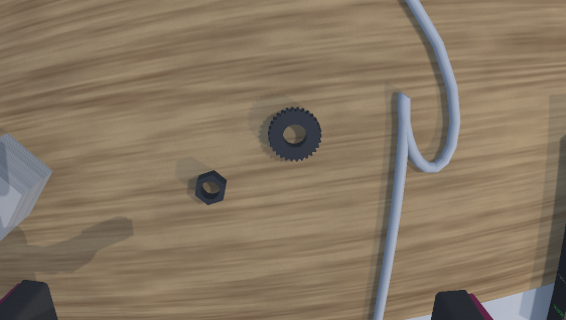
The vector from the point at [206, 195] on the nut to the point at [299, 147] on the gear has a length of 6 cm.
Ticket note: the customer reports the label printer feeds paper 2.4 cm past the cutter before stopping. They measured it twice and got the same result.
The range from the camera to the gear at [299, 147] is 23.2 cm.
